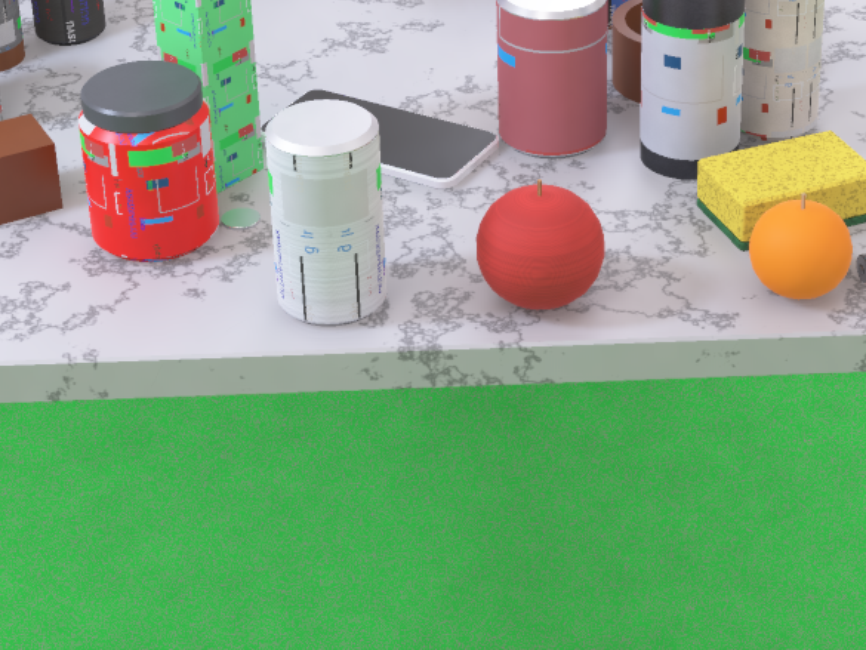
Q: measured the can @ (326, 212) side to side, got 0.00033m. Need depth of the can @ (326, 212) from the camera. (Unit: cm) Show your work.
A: 0.00033m can't be right, so I'll go by the picture.
True size: about 6.5 cm
Opposite edges: (271, 216), (383, 208)
Size in the image = sqrt((383 - 271)^2 + (216 - 208)^2) = 112 px
Focal length: about 2190 px
Distance = focal length * true size / size in the image = 2190 * 6.5 / 112 = 127.1 cm
